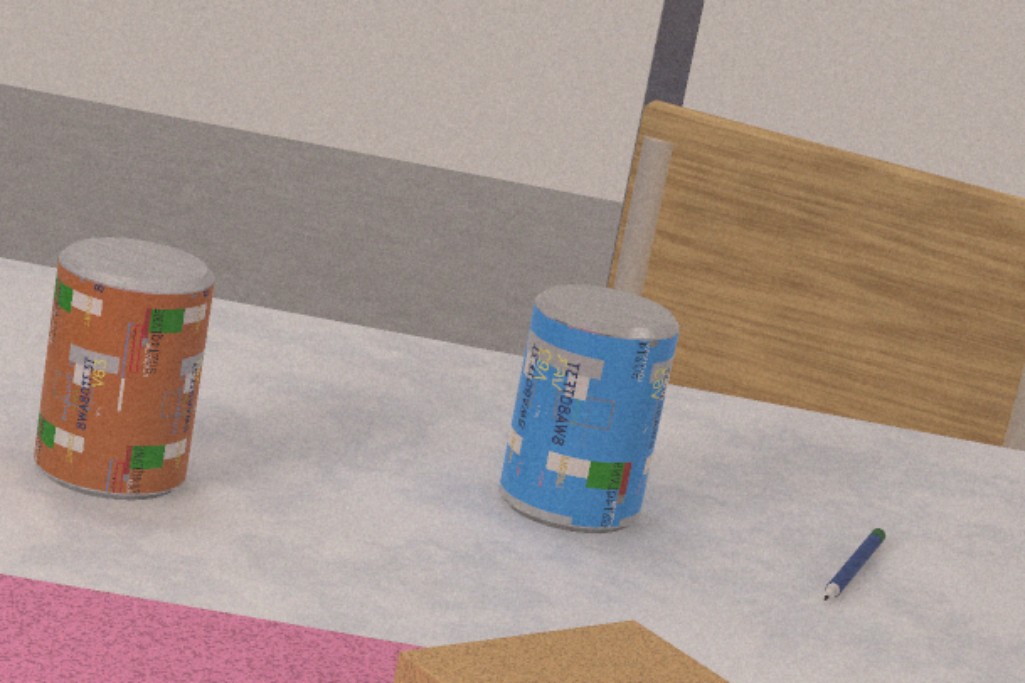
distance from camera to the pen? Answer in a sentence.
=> The distance between the lens and the pen is 1.41 m.
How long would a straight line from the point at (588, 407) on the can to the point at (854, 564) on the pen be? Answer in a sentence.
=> The straight-line distance between the point at (588, 407) on the can and the point at (854, 564) on the pen is 0.16 m.
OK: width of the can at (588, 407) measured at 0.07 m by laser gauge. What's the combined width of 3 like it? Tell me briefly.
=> That comes to 0.21 m.
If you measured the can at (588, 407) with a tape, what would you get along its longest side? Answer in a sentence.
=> The overall length of the can at (588, 407) works out to 0.12 m.
